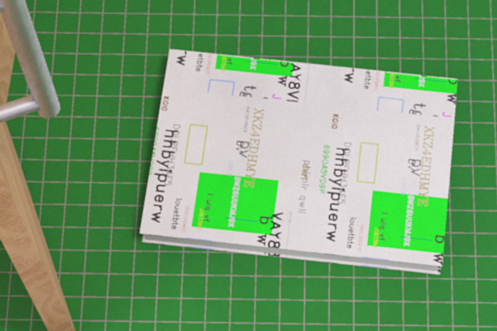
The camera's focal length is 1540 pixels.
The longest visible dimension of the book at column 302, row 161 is 190 millimeters.
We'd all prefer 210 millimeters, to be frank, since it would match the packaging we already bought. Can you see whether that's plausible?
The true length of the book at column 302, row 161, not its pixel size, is 190 millimeters.
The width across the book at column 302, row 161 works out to 131 millimeters.
